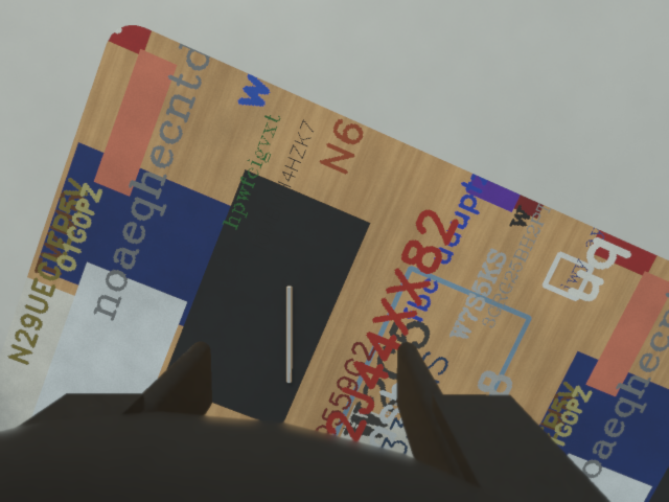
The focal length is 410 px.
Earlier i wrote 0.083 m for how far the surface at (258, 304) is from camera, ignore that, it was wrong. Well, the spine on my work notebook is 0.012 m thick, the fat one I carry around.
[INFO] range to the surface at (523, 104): 0.223 m.
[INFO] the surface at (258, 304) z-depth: 0.234 m.
